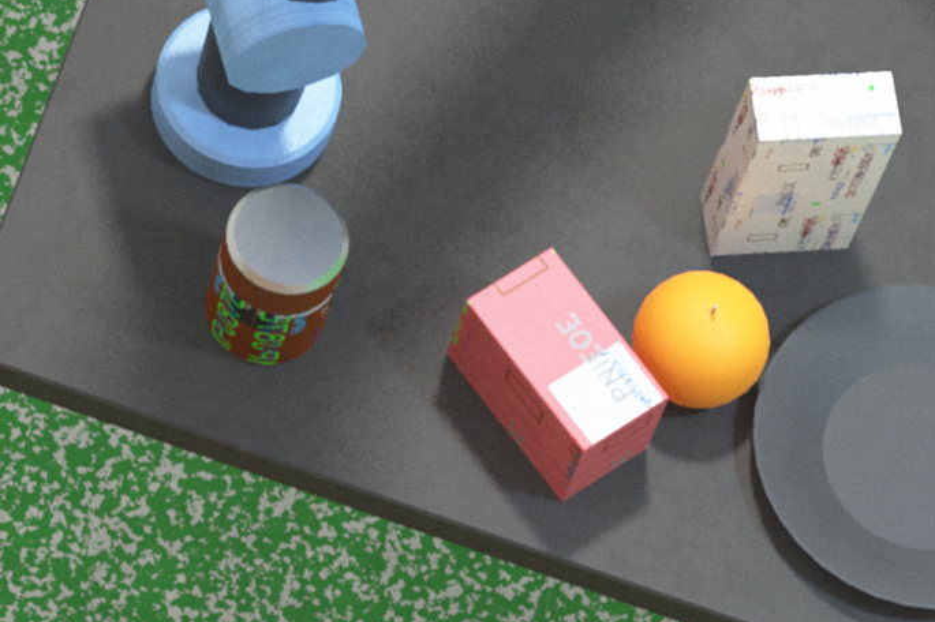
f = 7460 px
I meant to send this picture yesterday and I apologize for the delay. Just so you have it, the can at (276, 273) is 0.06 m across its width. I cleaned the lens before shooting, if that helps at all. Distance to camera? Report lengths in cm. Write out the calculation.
Physical span = 6.0 cm (from the question)
Opposite edges: (218, 254), (333, 293)
Span in the image = √((333 - 218)² + (293 - 254)²) = 121 px
Distance from the camera = focal length × physical span / span in the image = 7460 × 6.0 / 121 = 369.9 cm
